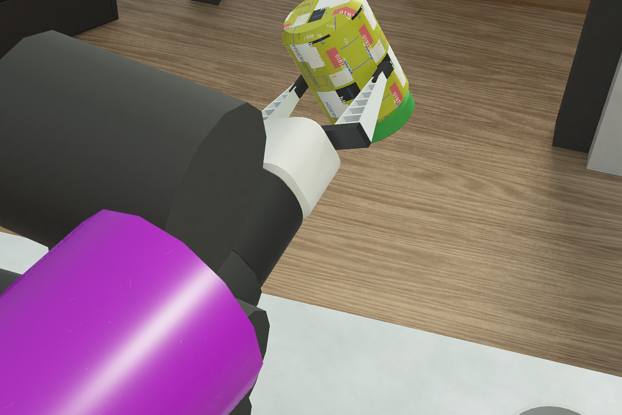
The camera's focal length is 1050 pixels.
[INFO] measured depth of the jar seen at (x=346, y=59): 77.2 centimeters
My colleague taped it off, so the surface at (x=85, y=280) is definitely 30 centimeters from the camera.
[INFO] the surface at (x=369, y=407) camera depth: 88.1 centimeters
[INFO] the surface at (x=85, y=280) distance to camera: 30 centimeters
